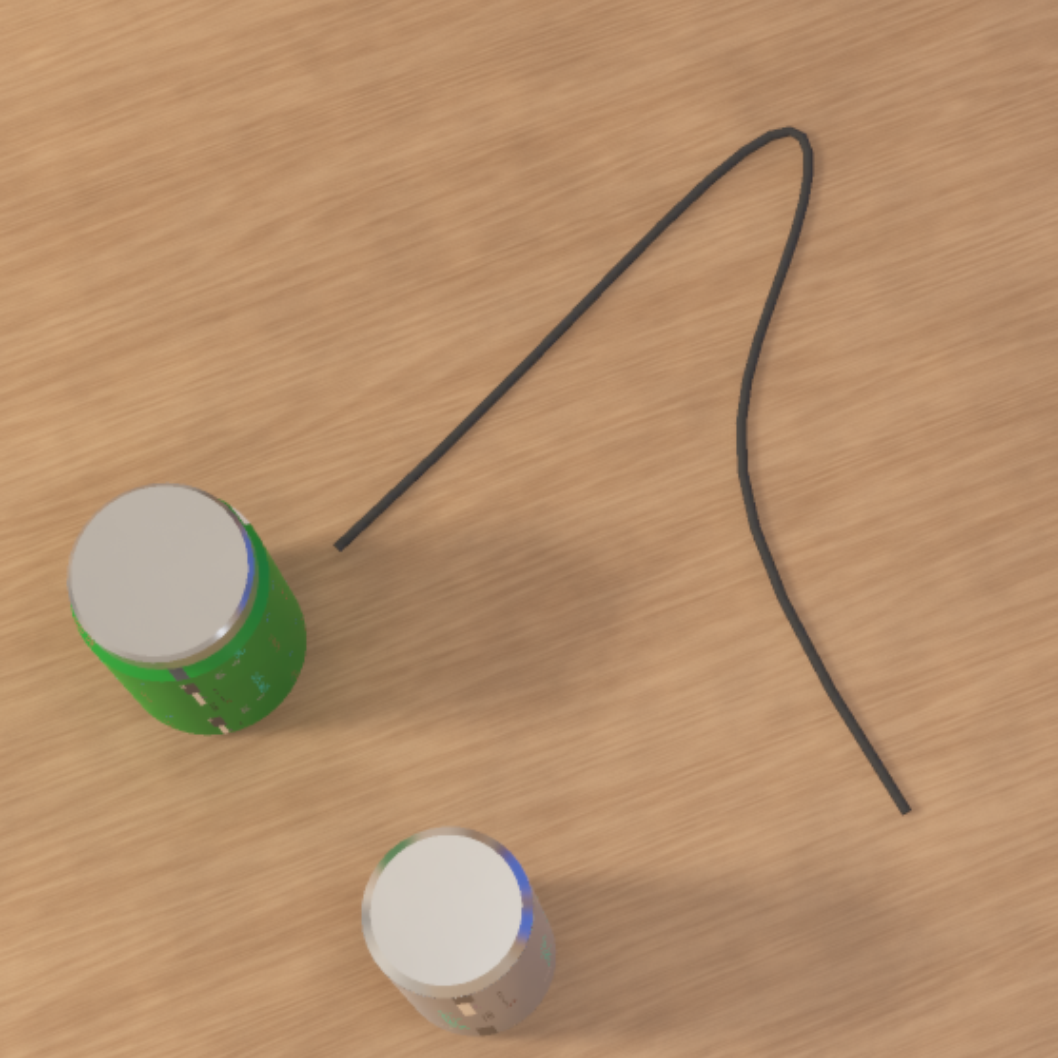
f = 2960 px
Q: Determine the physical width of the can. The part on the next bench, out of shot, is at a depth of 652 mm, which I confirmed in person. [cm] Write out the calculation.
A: Depth: about 112.8 cm
Edges: (383, 970), (535, 895)
Apparent size = sqrt((535 - 383)^2 + (970 - 895)^2) = 169 px
Actual size = depth * apparent size / focal length = 112.8 * 169 / 2960 = 6.4 cm
